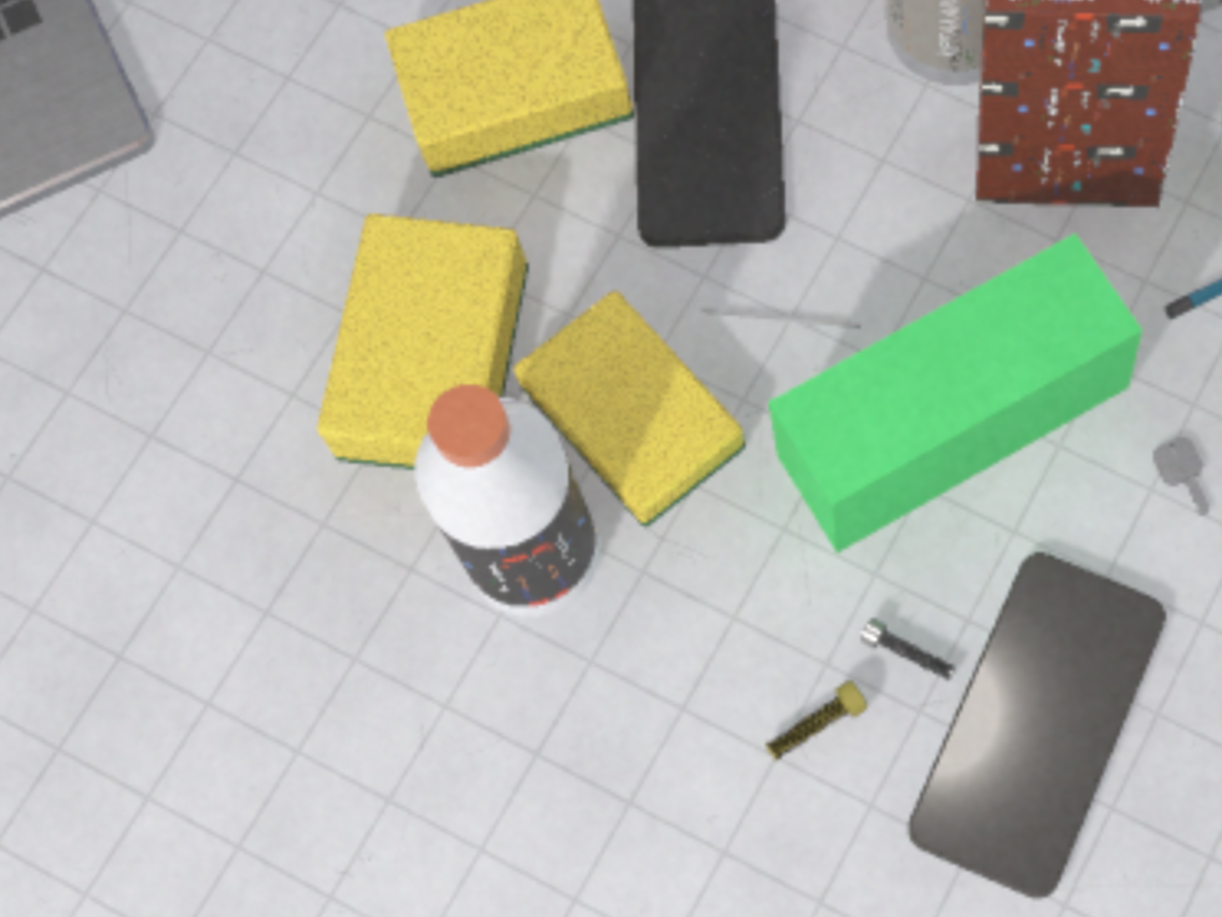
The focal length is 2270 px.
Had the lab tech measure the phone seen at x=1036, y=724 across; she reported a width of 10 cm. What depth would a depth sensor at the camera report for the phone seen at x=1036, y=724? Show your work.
Physical size ≈ 10.0 cm (as stated)
Endpoints: (964, 694), (1110, 755)
Apparent size = √((1110 - 964)² + (755 - 694)²) = 158 px
Distance = focal length × physical size / apparent size = 2270 × 10.0 / 158 = 143.7 cm
